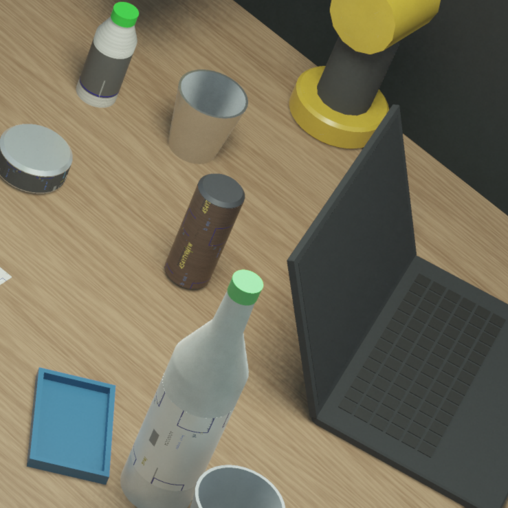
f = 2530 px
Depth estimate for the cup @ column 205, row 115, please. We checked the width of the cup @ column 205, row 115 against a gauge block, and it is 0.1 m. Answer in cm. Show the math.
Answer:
Physical span ≈ 10.0 cm (given)
Edge pixels: (176, 98), (229, 134)
Span in the image = √((229 - 176)² + (134 - 98)²) = 64 px
Depth = focal length × physical span / span in the image = 2530 × 10.0 / 64 = 395.3 cm
